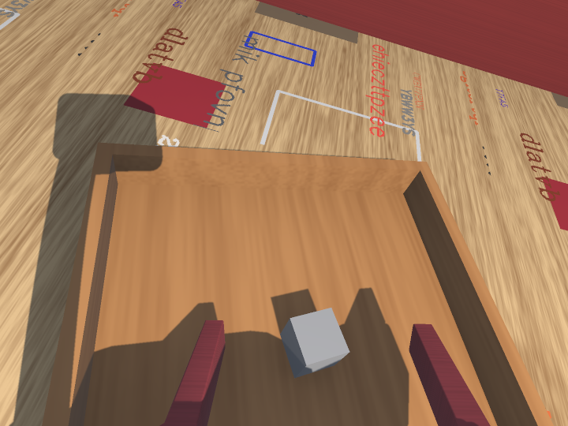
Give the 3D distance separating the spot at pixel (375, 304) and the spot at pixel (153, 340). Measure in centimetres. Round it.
9cm.
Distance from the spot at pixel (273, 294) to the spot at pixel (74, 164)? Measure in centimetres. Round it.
11cm.
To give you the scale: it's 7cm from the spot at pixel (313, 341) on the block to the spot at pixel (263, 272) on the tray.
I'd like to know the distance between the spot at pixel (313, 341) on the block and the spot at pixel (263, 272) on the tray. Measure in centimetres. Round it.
7cm.
